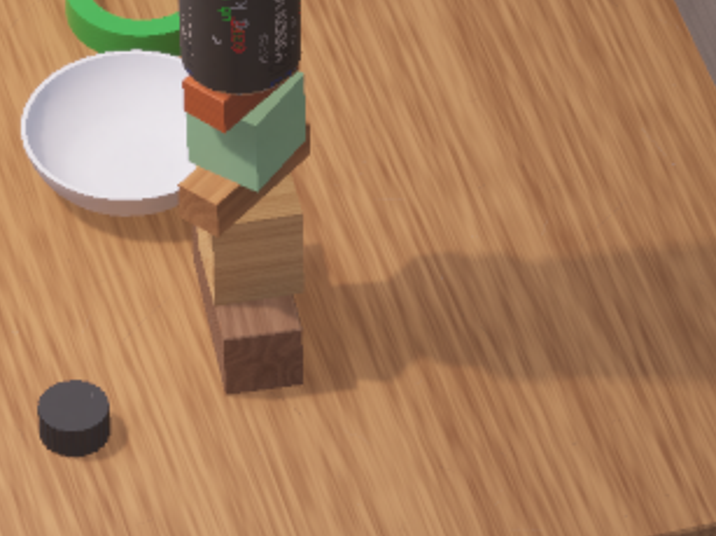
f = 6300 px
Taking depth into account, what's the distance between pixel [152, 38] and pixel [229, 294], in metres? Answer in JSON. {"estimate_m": 0.29}
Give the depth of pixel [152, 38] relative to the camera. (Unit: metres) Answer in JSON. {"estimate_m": 4.19}
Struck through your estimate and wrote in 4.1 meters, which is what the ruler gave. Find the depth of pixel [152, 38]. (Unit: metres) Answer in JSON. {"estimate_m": 4.1}
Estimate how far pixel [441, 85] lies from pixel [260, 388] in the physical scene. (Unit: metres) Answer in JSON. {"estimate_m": 0.3}
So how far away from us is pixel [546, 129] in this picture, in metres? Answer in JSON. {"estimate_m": 4.07}
